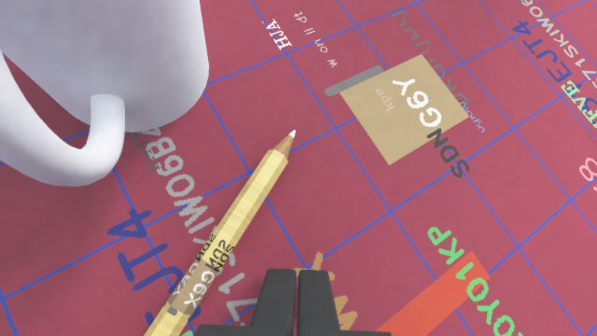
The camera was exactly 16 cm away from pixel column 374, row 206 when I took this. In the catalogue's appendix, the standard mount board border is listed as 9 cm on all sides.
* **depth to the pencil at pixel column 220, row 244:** 12.9 cm
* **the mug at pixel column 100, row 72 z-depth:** 10.4 cm
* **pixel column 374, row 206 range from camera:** 16 cm
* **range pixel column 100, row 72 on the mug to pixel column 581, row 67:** 31.6 cm
